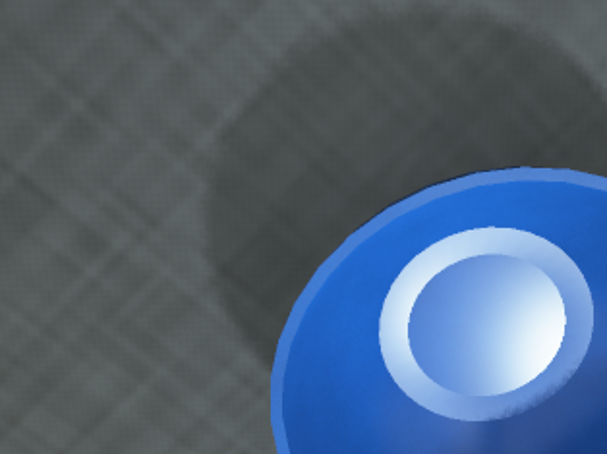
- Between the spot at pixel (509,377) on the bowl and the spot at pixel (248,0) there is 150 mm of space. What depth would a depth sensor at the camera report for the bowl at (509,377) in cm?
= 26.5
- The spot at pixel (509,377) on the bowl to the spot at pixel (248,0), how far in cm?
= 15
